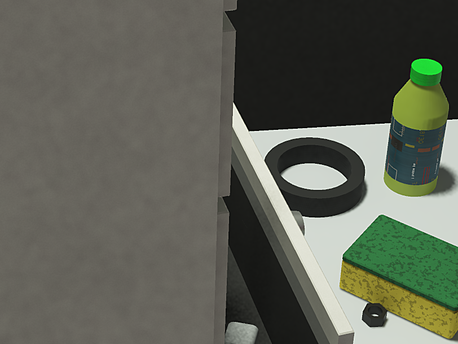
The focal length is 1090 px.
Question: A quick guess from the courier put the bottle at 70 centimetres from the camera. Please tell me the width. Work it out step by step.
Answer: Depth ≈ 107.9 cm
Edges: (390, 123), (444, 131)
Apparent span = sqrt((444 - 390)^2 + (131 - 123)^2) = 55 px
Actual span = depth * apparent span / focal length = 107.9 * 55 / 1090 = 5.4 cm
